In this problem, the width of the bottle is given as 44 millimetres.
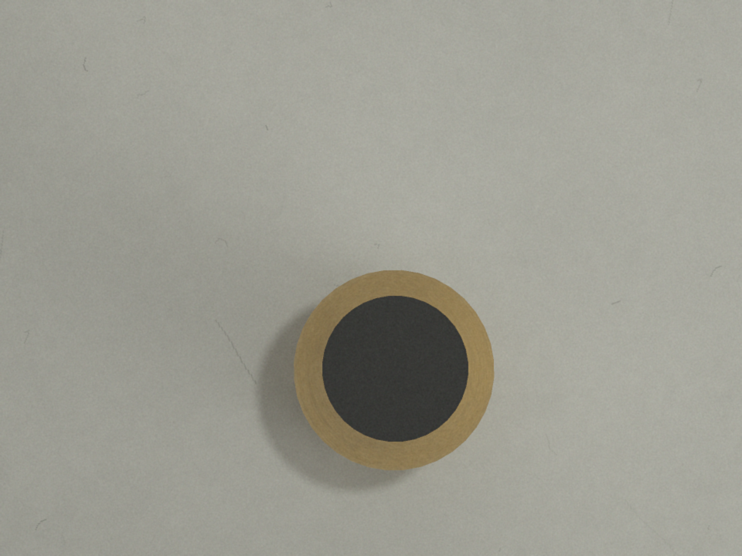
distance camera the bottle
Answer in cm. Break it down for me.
True span ≈ 4.4 cm (given)
Endpoints: (294, 370), (493, 370)
Span in pixels = 493 - 294 = 199 px
Focal length ≈ 2240 px
Distance = focal length · true span / span in pixels = 2240 · 4.4 / 199 = 49.5 cm
